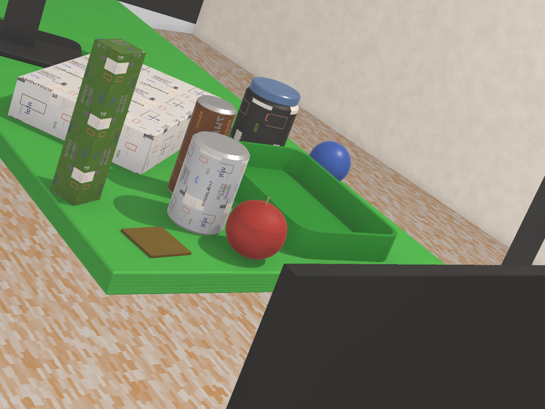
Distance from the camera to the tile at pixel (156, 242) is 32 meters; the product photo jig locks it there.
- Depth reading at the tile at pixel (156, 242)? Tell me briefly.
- That 32 meters doesn't fit this picture. I'd estimate 1.177 meters.
